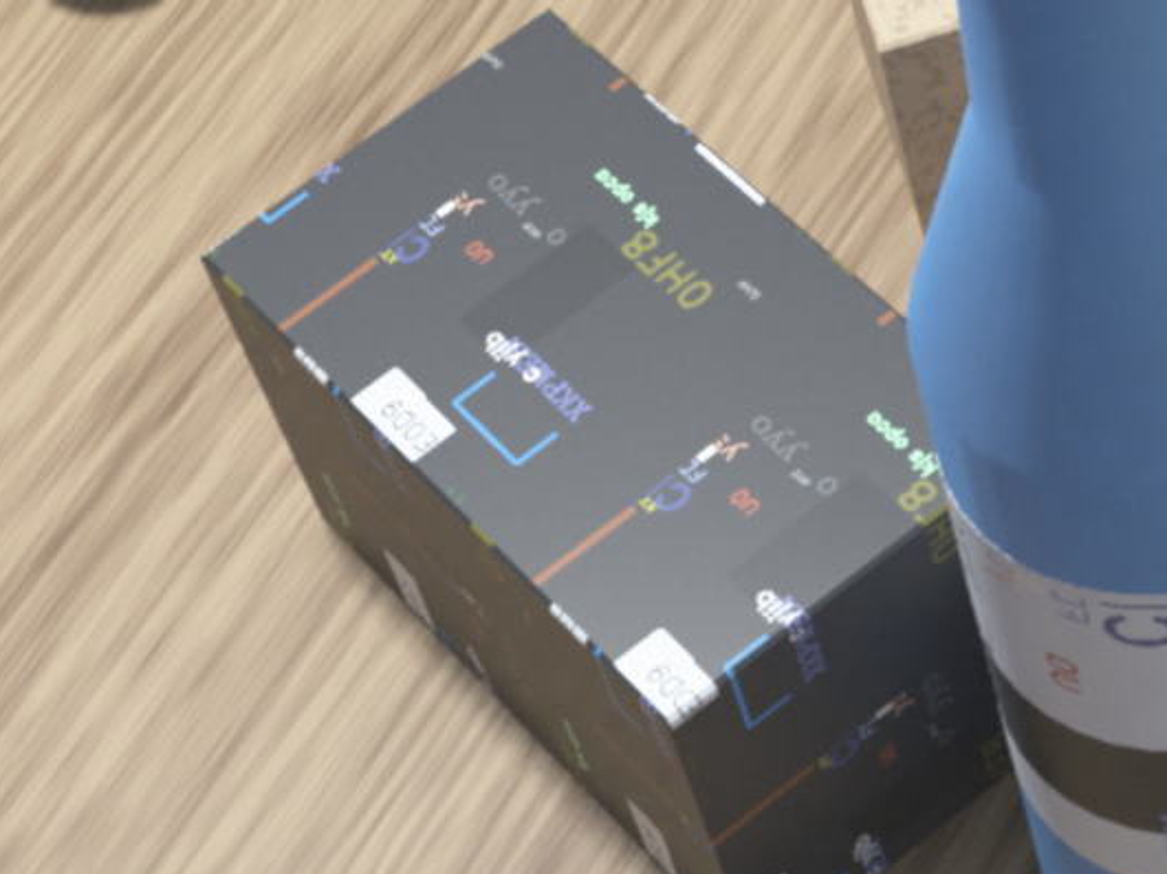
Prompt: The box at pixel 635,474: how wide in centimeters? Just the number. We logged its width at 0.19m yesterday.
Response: 19

